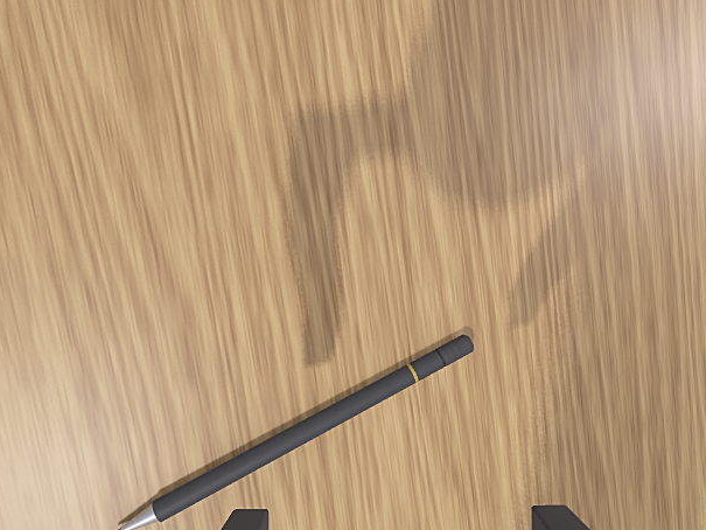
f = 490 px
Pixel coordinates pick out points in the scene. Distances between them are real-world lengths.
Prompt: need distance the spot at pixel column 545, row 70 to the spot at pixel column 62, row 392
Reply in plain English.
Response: Close to 20.9 cm.

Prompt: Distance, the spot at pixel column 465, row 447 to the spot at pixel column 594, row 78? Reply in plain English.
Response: That's roughly 15.7 cm.

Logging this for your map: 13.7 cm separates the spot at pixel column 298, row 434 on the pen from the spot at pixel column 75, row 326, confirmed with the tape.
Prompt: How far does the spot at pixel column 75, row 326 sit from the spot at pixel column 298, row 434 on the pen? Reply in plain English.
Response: Based on your figure, 13.7 cm.

